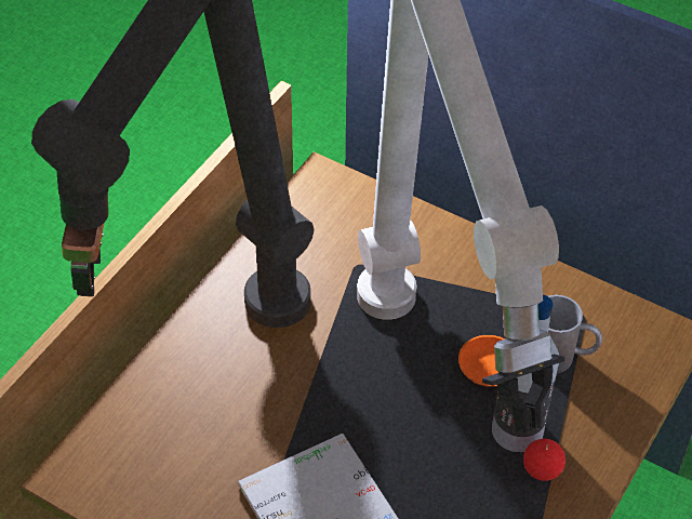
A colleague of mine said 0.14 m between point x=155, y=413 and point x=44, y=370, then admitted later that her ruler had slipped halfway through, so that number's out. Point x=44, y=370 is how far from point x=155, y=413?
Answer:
Estimated: 0.18 m.
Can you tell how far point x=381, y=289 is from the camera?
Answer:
2.18 m or so.
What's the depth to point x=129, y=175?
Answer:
It's roughly 3.23 m from the lens.
